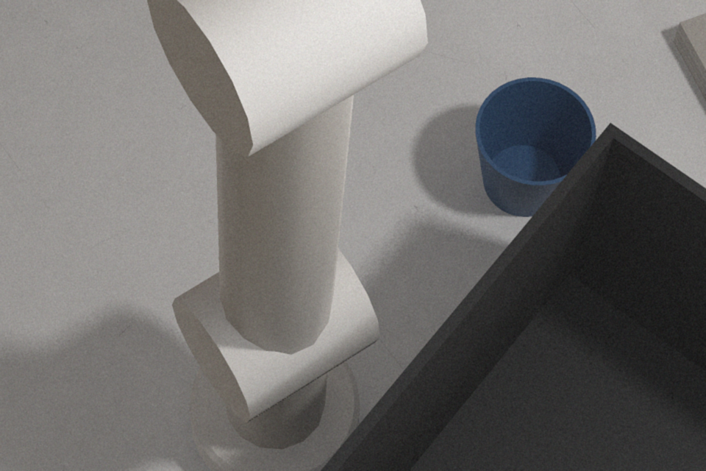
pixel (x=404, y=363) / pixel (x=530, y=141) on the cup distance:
0.2 m.
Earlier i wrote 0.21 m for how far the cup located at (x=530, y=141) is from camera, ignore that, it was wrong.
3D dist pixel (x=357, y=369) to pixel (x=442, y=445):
0.08 m.
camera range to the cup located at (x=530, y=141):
1.6 m.
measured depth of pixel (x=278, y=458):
1.46 m.
